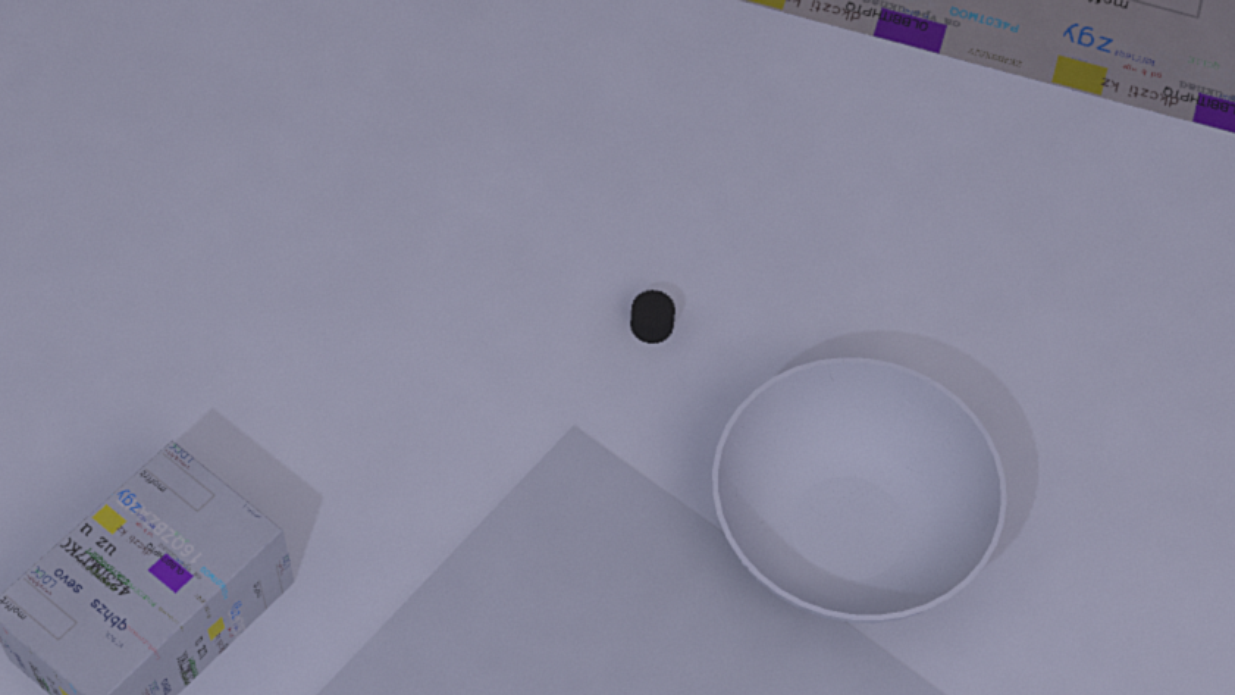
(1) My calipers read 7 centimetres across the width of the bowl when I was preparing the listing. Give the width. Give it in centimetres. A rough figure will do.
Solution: 7
